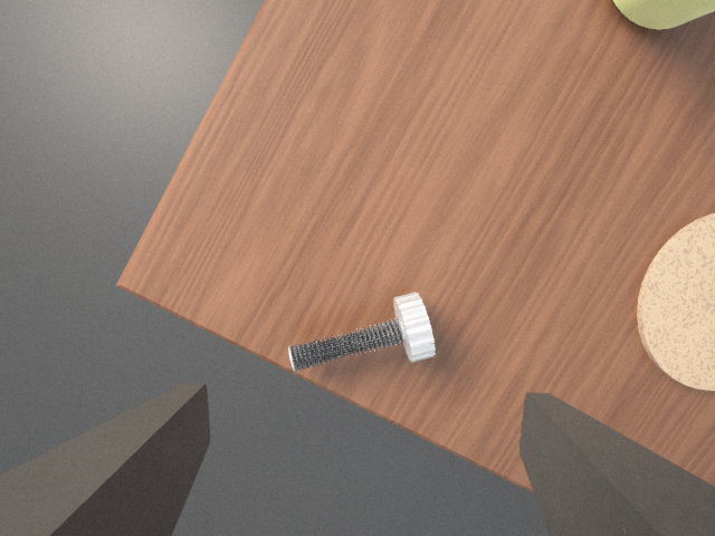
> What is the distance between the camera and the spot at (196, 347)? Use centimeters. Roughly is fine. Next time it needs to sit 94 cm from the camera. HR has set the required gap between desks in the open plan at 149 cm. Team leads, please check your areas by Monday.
104
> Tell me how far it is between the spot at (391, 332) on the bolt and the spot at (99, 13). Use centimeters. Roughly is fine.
100
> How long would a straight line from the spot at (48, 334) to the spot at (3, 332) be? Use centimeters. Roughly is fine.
9
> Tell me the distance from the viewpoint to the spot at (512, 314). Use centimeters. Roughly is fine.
23
